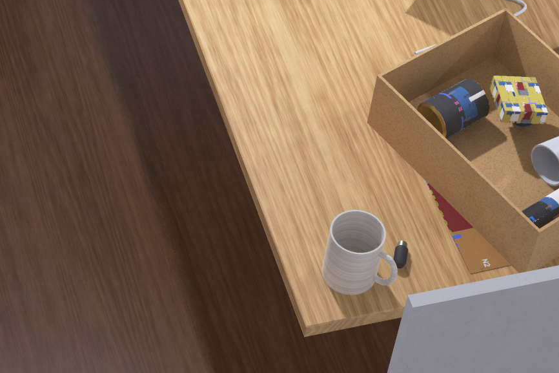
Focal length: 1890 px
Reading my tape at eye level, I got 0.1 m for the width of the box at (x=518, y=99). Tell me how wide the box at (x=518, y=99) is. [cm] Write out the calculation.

True span = 10.0 cm (your figure)
No estimate is needed, so the answer is 10.0 cm.
